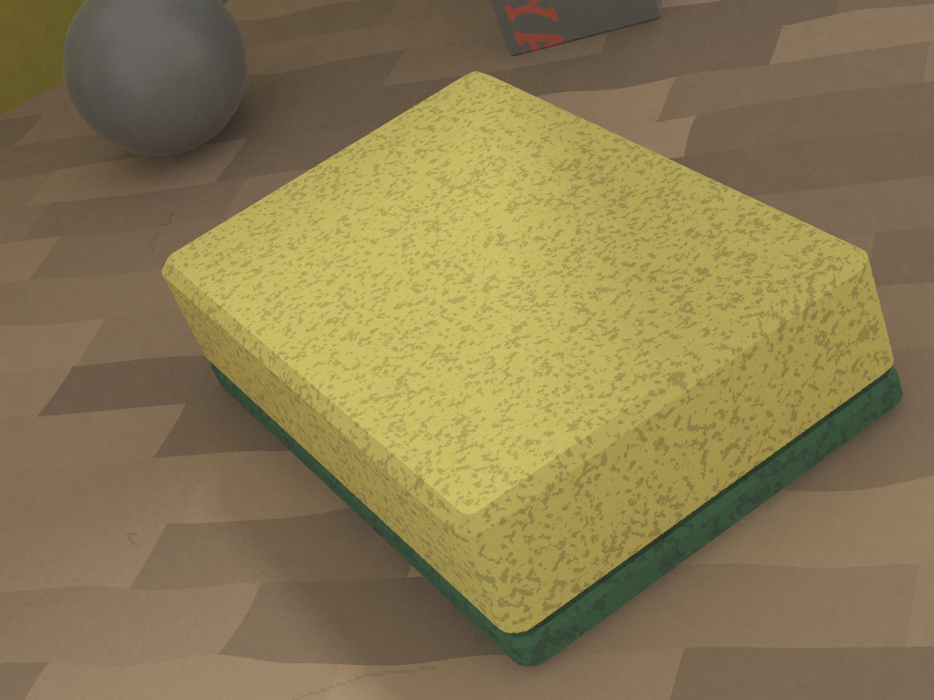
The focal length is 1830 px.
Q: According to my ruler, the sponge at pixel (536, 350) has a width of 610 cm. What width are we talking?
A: I think there's been a mix-up: it looks like 8.3 cm, not 610 cm.
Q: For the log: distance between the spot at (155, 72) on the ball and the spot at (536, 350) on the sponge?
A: 17 cm.
